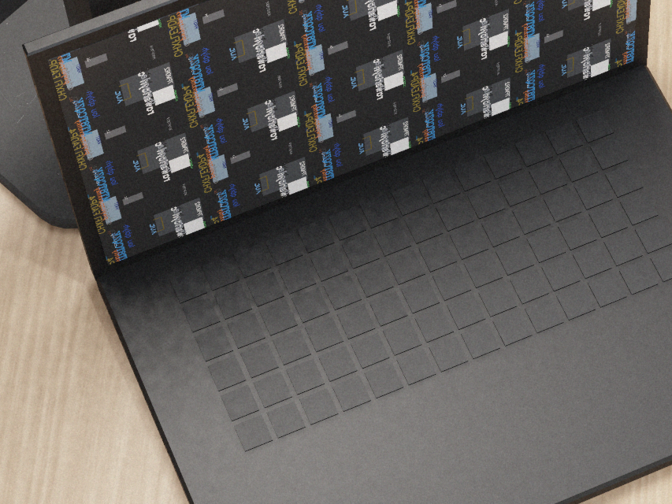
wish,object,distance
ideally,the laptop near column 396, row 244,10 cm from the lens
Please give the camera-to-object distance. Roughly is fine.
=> 133 cm
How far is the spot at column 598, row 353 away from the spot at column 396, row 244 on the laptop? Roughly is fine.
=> 13 cm
